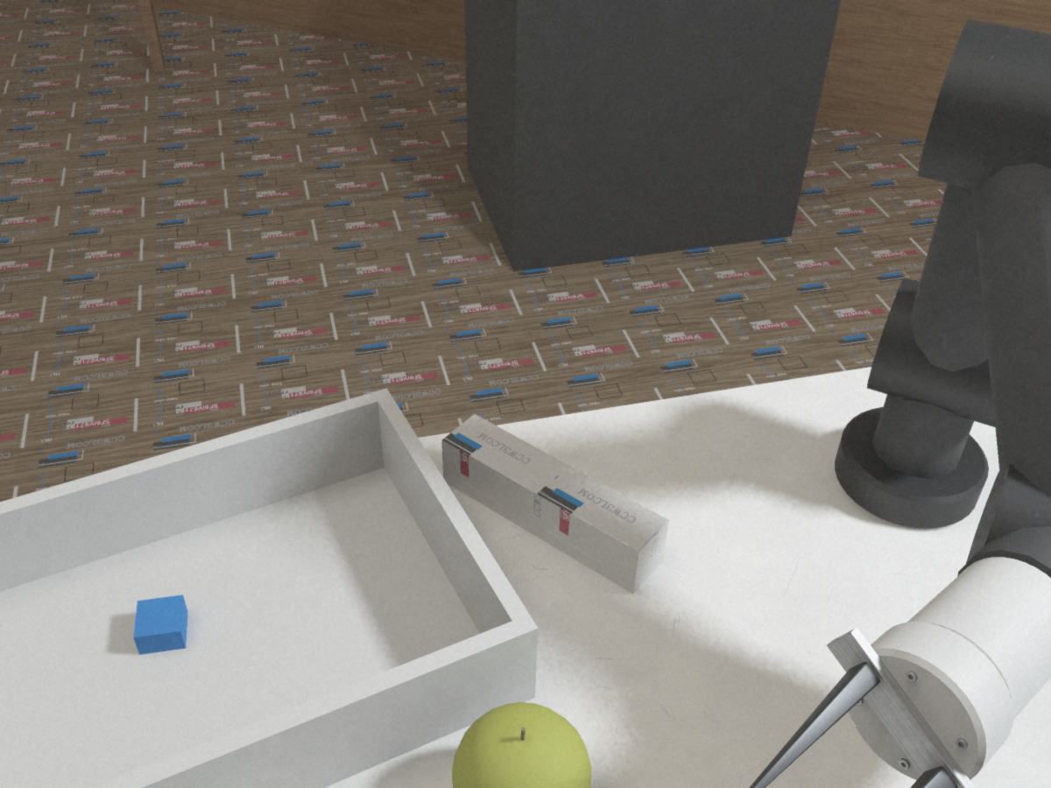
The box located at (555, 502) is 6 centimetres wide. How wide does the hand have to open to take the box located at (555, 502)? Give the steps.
Real span ≈ 6.0 cm (your figure)
No estimate is needed, so the answer is 6.0 cm.
